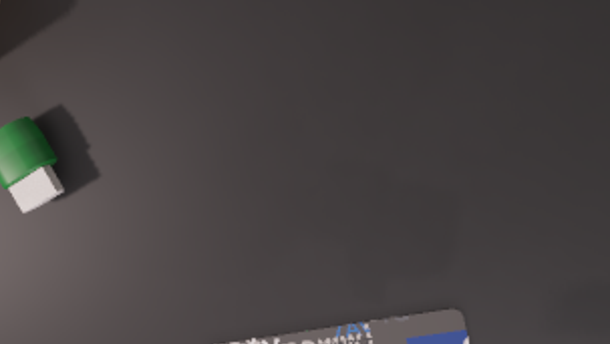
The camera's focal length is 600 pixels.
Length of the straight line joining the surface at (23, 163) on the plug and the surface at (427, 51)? About 13.1 centimeters.
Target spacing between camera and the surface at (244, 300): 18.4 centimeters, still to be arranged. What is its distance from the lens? About 20.2 centimeters.
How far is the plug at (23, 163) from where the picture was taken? About 19 centimeters.
